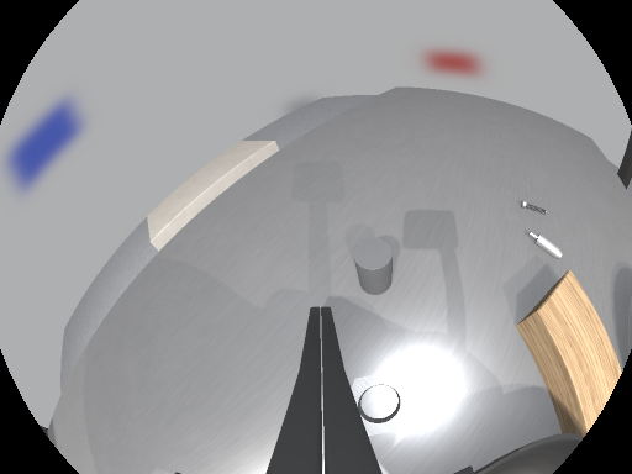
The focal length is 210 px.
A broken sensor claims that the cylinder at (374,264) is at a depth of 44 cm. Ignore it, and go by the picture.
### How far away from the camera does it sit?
13 cm.

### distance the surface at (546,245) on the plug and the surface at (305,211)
27.4 cm.

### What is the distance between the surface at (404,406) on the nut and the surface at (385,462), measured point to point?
4.9 cm.

